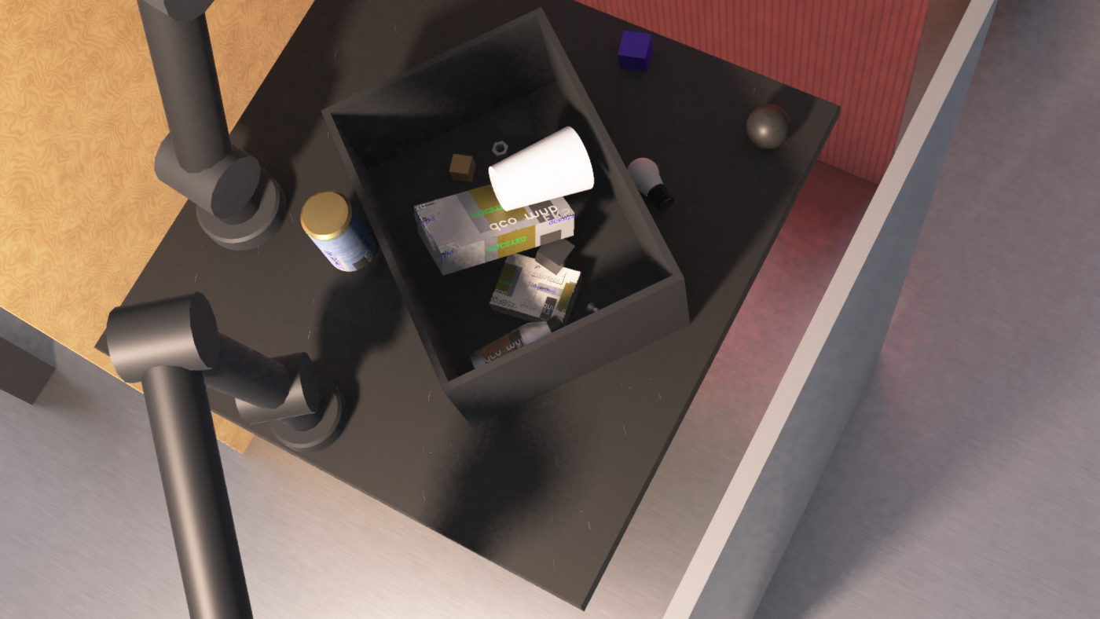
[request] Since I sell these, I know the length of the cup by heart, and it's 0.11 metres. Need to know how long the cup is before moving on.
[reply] Along its longest axis, the cup measures 0.11 metres.
